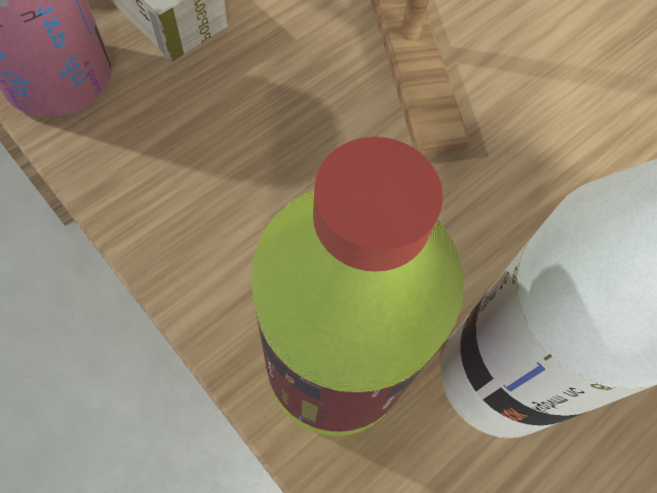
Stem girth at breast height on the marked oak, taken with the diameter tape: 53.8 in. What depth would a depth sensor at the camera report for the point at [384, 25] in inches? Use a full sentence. The point at [384, 25] is at a depth of 14.8 in.
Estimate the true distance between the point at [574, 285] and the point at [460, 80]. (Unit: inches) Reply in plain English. Straight-line distance, the point at [574, 285] to the point at [460, 80]: 9.4 in.
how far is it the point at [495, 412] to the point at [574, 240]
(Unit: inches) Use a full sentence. In the real scene, the point at [495, 412] and the point at [574, 240] are separated by 4.5 in, point to point.
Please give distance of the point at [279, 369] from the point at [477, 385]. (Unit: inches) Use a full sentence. The straight-line distance between the point at [279, 369] and the point at [477, 385] is 3.5 in.
